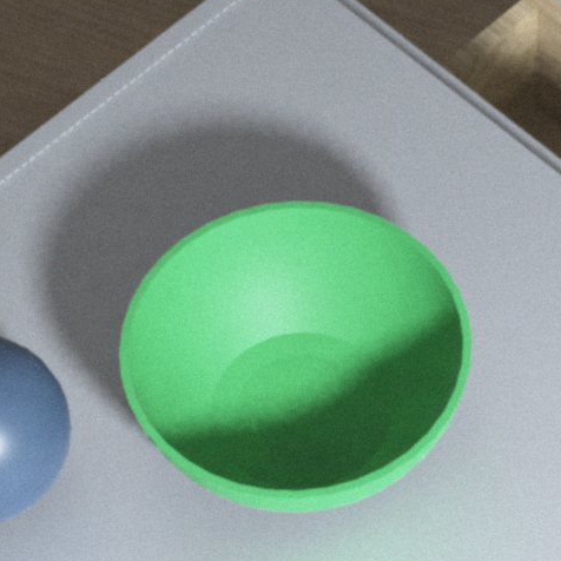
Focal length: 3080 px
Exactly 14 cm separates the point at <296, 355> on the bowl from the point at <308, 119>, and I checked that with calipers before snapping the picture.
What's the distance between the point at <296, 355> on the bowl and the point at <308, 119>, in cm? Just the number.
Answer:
14
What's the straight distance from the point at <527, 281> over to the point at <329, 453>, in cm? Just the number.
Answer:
13.3
